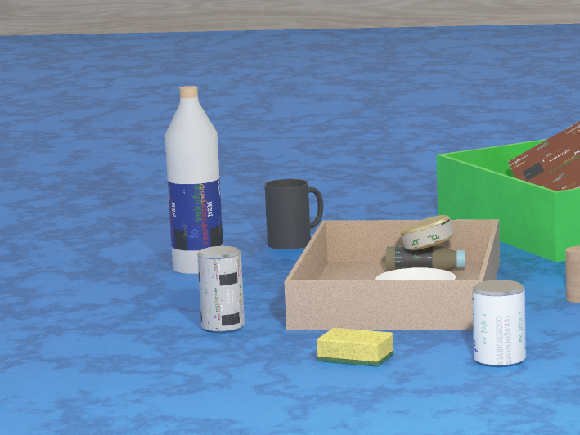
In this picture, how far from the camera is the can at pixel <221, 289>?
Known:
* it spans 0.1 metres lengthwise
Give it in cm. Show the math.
Physical size = 10.0 cm (from the question)
Edge pixels: (218, 246), (223, 331)
Apparent size = sqrt((223 - 218)**2 + (331 - 246)**2) = 85 px
Focal length ~ 2030 px
Depth = focal length * physical size / apparent size = 2030 * 10.0 / 85 = 238.8 cm
